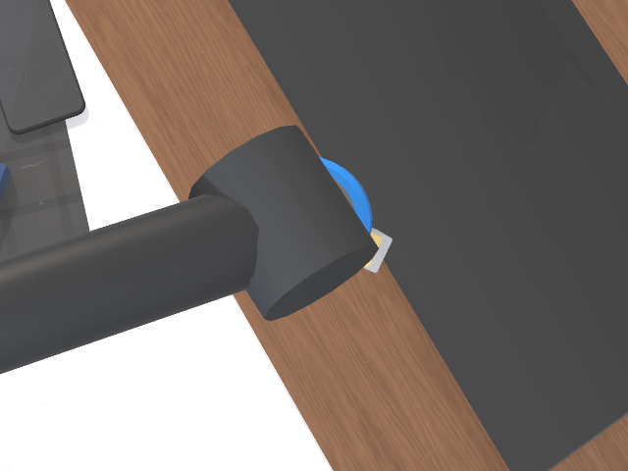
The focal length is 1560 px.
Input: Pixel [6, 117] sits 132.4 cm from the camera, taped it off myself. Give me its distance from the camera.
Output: Measured from the camera, pixel [6, 117] is 132.4 cm away.
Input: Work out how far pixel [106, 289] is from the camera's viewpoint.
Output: Seen from the camera, pixel [106, 289] lies at a depth of 75.1 cm.
